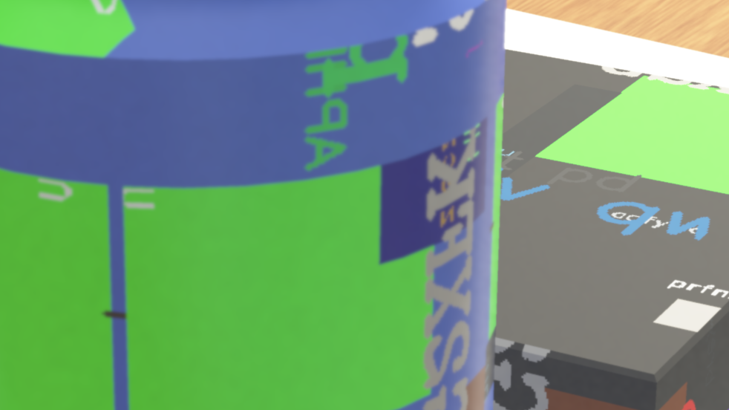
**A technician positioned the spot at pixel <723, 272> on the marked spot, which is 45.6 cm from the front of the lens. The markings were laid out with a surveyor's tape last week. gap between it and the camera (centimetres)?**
45.6 cm.

